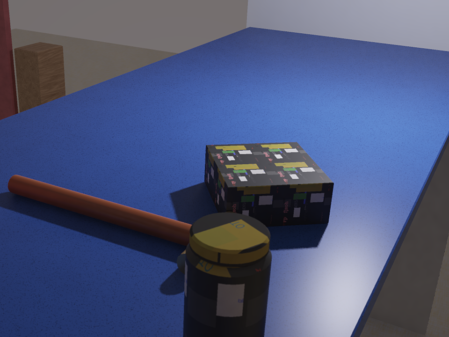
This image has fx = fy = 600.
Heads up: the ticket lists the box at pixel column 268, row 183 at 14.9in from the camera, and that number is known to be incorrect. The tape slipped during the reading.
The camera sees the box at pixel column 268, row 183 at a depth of 28.3in.
